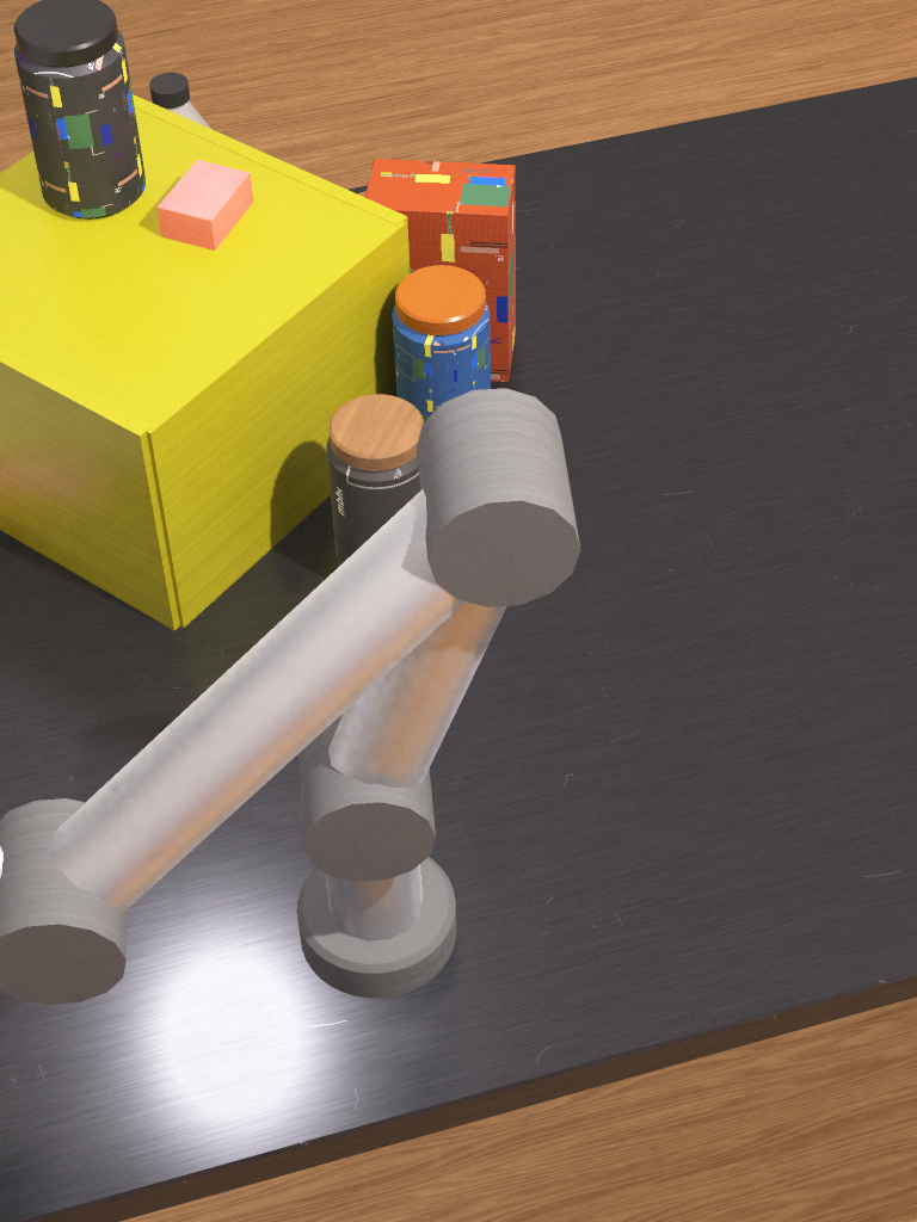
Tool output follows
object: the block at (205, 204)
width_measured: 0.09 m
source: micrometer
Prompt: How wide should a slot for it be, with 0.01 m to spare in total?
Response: 0.1 m

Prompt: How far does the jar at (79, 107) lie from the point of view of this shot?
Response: ~1.96 m

